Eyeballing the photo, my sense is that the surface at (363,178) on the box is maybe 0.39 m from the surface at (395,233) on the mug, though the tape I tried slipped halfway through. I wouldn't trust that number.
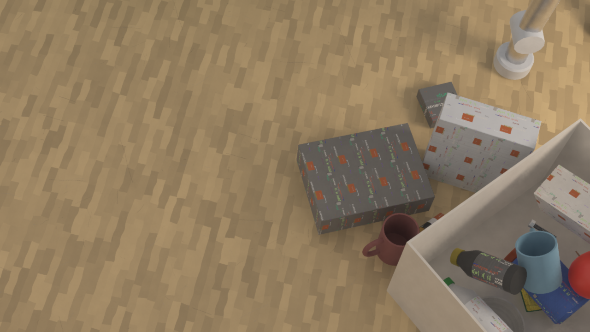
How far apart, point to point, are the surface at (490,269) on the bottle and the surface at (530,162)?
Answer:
0.21 m.
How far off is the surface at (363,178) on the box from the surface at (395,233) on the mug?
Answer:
0.12 m.
